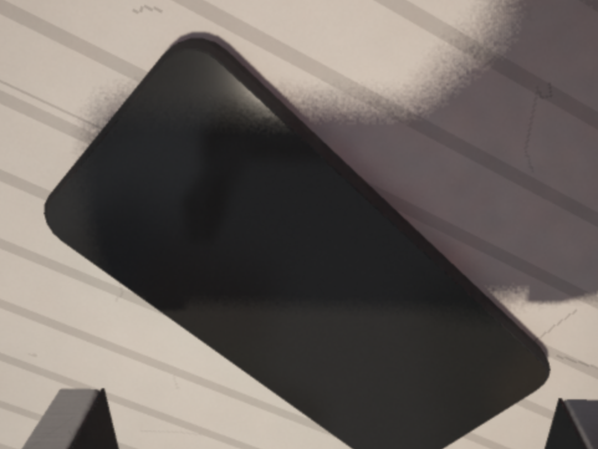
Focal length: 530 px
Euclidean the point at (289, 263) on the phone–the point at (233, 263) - 1.7cm.
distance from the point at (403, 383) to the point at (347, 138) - 8.7cm.
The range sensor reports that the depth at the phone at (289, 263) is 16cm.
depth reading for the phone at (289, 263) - 16cm.
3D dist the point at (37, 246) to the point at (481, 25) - 14.8cm.
